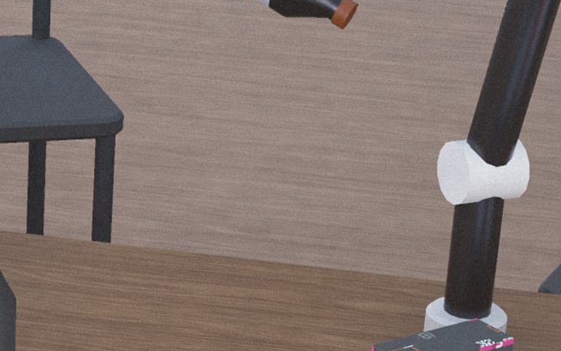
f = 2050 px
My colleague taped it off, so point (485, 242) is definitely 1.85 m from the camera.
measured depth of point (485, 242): 1.85 m.
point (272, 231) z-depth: 3.98 m.
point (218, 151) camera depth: 4.4 m.
